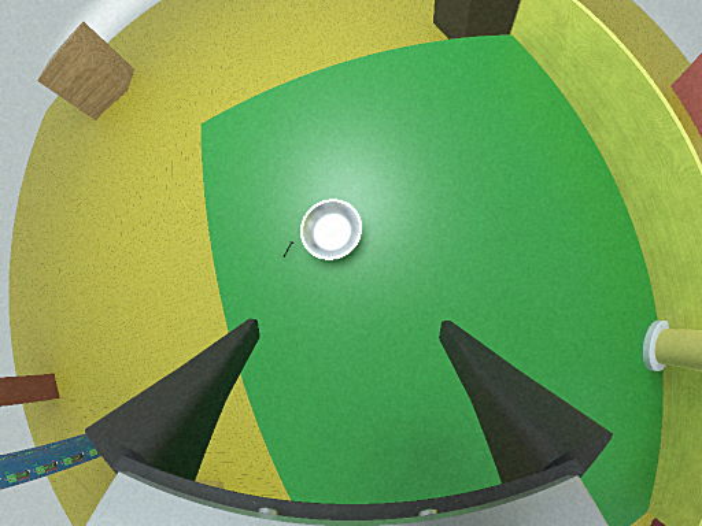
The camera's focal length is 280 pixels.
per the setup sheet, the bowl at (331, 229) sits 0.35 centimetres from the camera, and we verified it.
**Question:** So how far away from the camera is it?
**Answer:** About 37.7 centimetres, going by the photo. Is 0.35 centimetres a typo?

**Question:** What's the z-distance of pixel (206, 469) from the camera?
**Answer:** 94.4 centimetres

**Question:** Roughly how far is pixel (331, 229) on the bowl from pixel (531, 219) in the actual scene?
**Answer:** 28.8 centimetres

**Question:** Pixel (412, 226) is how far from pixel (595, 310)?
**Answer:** 31.7 centimetres

